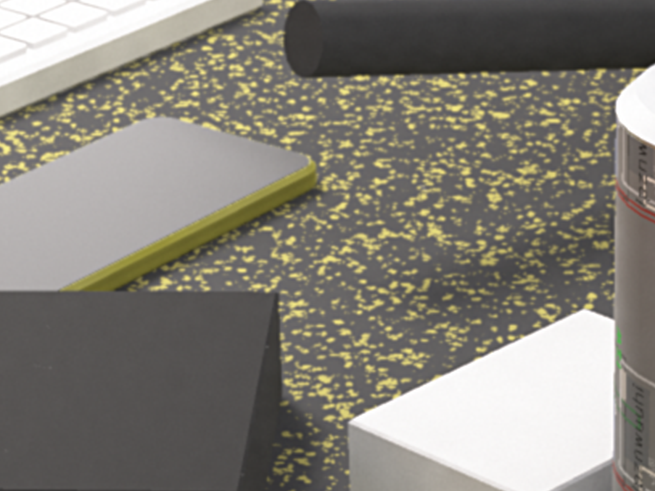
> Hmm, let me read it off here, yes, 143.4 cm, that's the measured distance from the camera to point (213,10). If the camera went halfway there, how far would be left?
71.7 cm
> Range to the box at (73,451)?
approximately 98.3 cm
